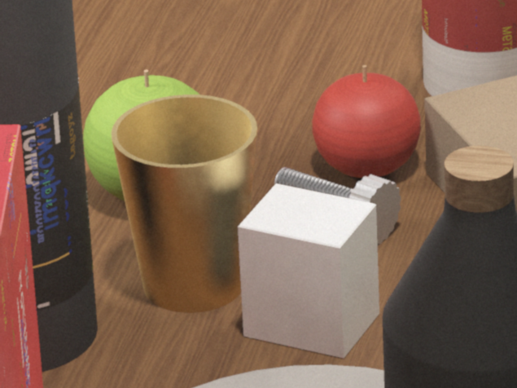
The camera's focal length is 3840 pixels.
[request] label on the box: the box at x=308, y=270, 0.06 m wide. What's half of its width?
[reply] 0.03 m
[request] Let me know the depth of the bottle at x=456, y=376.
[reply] approx. 1.24 m
